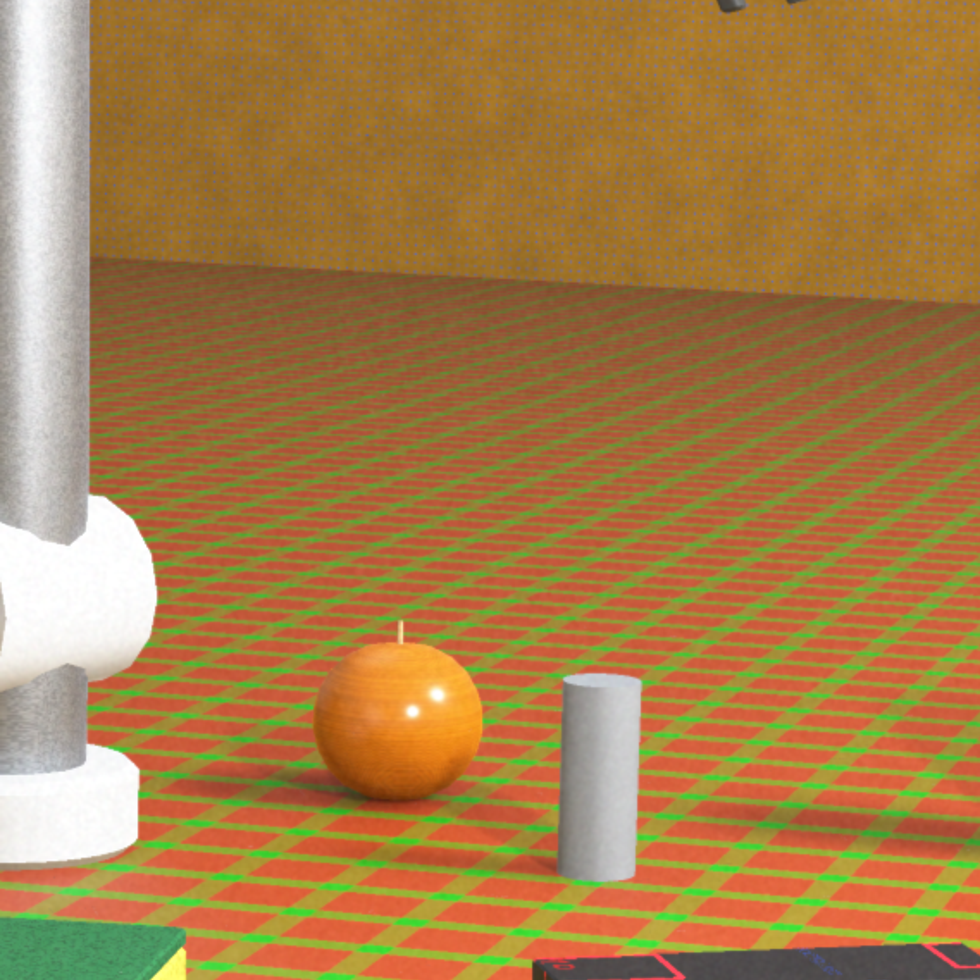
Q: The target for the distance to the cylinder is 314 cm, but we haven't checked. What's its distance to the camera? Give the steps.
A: Physical size ≈ 8.3 cm
Edges: (595, 881), (602, 674)
Apparent size = √((602 - 595)² + (881 - 674)²) = 207 px
Focal length ≈ 4060 px
Distance from the camera = focal length · physical size / apparent size = 4060 · 8.3 / 207 = 162.8 cm
